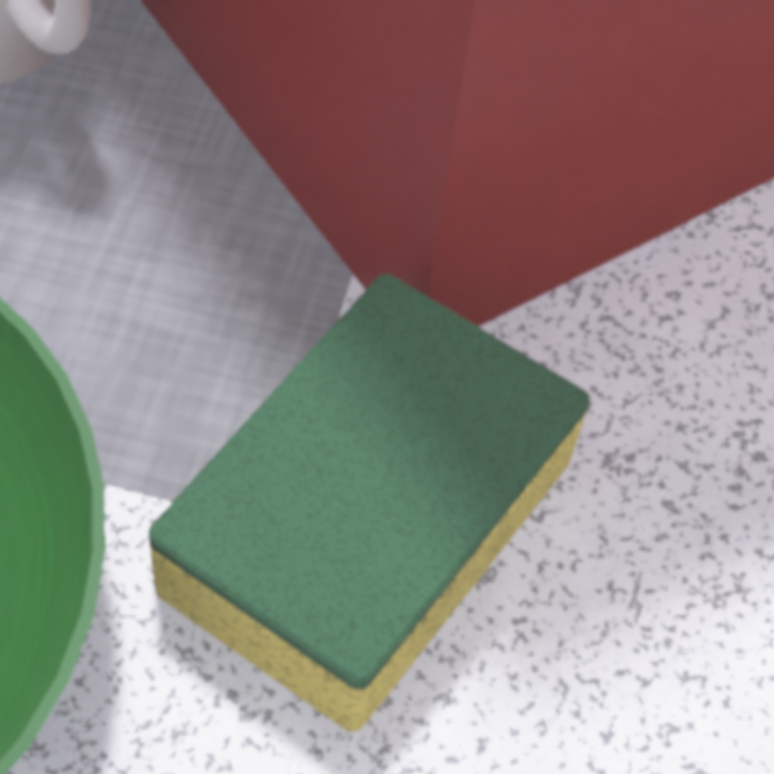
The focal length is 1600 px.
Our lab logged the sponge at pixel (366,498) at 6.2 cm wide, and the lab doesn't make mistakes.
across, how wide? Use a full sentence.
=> The width of the sponge at pixel (366,498) is 6.2 cm.
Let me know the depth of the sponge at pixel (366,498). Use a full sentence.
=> The sponge at pixel (366,498) has a depth from the camera of 35 cm.
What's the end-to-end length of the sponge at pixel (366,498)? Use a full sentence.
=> The span of the sponge at pixel (366,498) along its longest direction is 9.4 cm.
